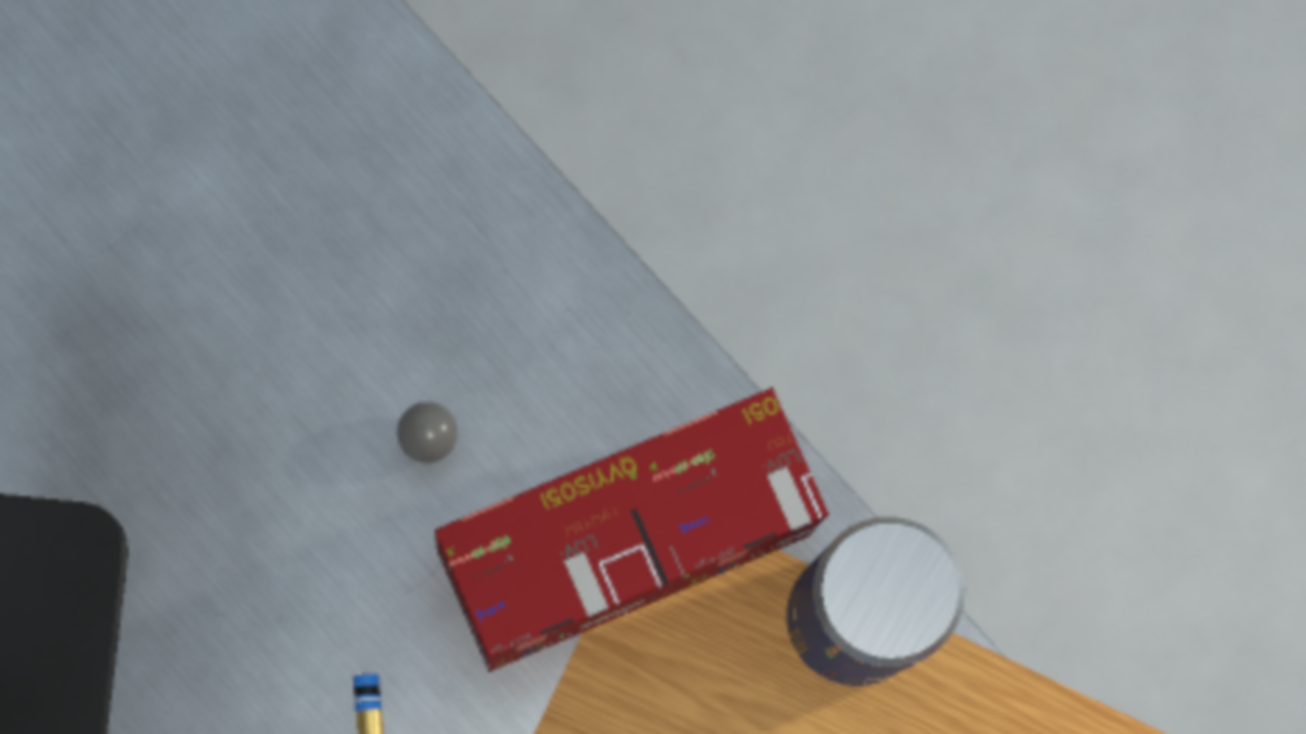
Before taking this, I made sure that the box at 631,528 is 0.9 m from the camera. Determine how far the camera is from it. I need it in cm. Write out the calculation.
Depth = 90.0 cm (as stated)
No estimate is needed, so the answer is 90.0 cm.
